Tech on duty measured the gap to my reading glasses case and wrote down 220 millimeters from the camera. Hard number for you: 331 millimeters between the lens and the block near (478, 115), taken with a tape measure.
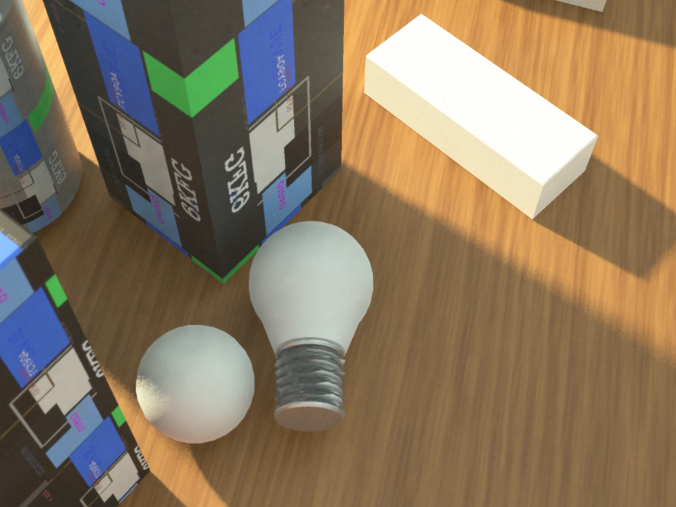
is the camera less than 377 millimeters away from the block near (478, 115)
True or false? true
